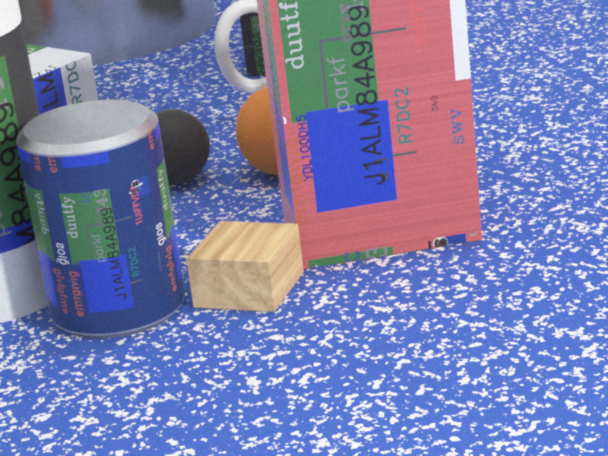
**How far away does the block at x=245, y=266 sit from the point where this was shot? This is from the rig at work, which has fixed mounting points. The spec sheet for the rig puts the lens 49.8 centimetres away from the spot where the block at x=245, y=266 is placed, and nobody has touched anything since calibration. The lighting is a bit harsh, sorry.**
49.8 centimetres

